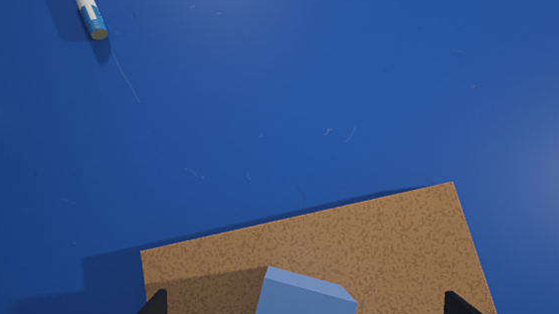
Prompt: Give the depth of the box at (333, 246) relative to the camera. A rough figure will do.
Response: Looks like 23cm.

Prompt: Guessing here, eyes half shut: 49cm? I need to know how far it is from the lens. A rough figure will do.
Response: Close to 23cm.

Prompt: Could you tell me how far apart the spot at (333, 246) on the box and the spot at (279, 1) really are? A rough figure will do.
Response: About 22cm apart.

